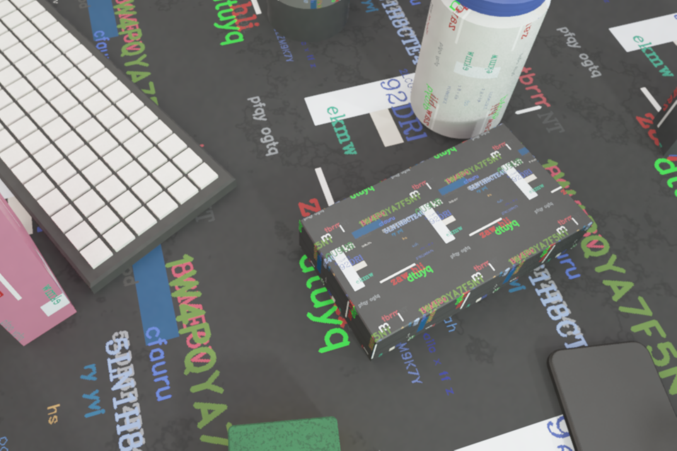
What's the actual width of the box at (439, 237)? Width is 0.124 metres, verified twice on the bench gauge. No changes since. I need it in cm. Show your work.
Real size = 12.4 cm, as given
There's nothing to calculate: the width is 12.4 cm.
